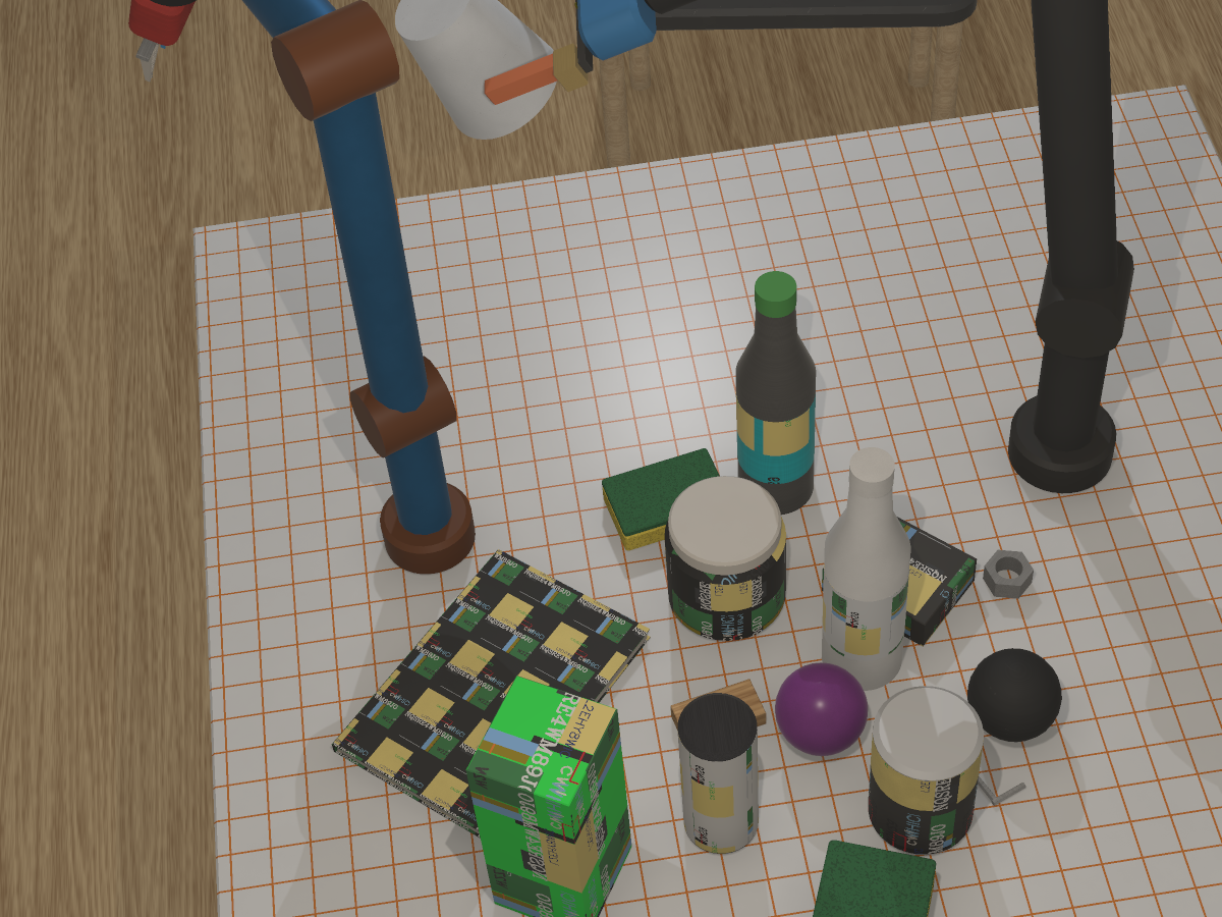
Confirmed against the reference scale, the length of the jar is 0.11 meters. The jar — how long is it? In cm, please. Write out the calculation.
True size = 11.0 cm (from the question)
So the length is 11.0 cm.
